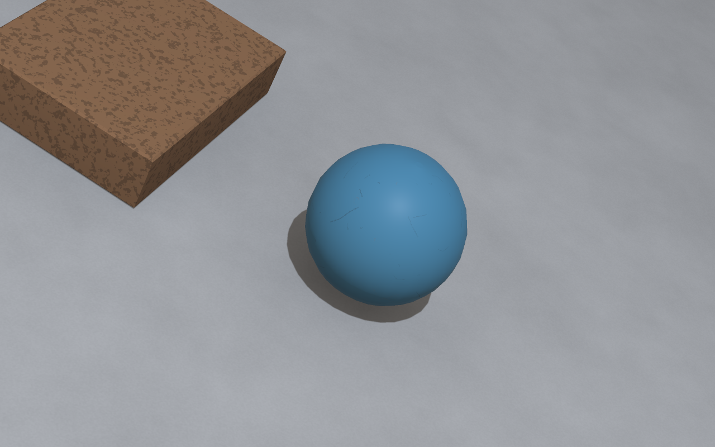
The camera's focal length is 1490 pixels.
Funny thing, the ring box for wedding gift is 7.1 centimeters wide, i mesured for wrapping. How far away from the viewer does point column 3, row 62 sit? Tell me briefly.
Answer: Depth: 51.3 centimeters.
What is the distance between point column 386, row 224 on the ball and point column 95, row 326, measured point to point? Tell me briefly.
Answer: 10 centimeters
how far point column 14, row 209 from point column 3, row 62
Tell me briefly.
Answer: It comes to 5.4 centimeters.
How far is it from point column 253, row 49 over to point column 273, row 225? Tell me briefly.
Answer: ~7.9 centimeters
